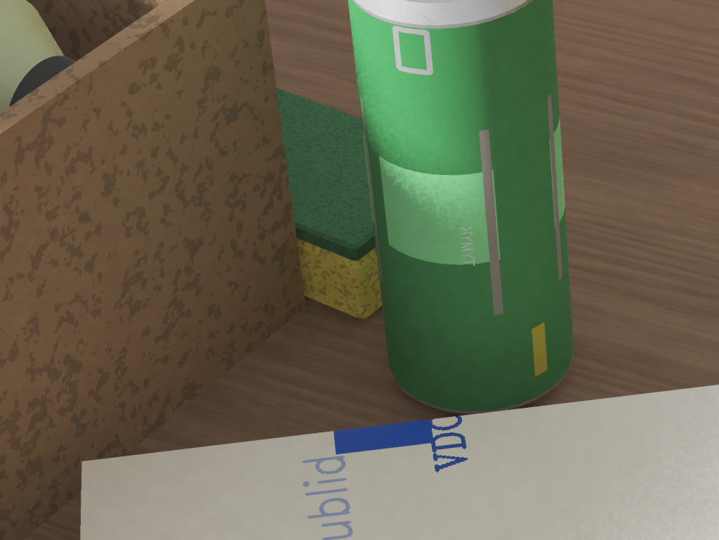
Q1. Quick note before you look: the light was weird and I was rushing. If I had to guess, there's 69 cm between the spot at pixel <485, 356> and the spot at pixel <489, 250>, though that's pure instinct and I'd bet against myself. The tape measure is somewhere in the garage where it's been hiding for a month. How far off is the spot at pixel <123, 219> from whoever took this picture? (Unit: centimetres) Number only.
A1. 71.5

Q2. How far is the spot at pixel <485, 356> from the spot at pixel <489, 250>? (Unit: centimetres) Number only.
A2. 3.5

